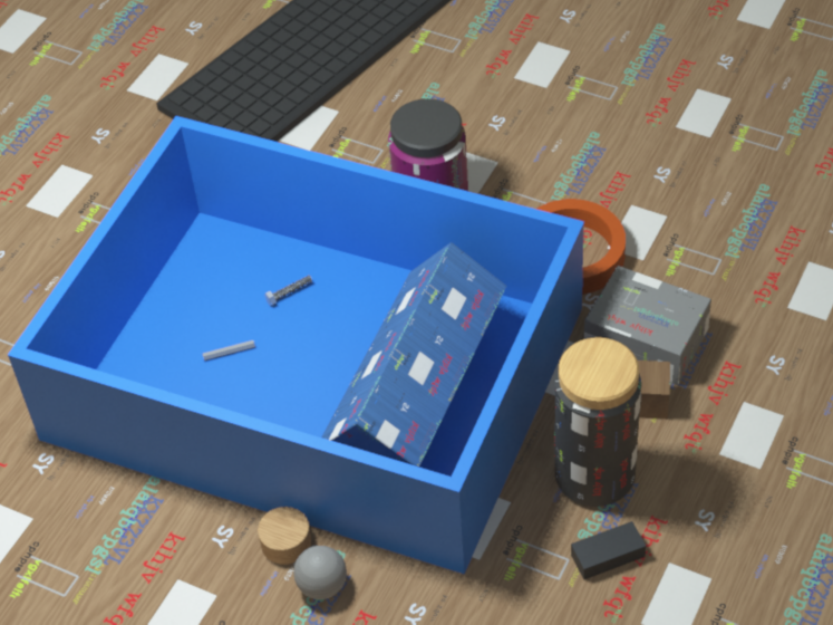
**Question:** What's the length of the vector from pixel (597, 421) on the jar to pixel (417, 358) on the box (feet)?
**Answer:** Approximately 0.6ft

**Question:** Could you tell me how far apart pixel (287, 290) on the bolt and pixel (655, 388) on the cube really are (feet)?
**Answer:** Approximately 1.2ft

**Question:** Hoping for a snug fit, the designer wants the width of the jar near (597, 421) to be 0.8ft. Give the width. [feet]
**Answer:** Approximately 0.2ft

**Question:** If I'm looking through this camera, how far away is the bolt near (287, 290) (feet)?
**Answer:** Approximately 5.4ft

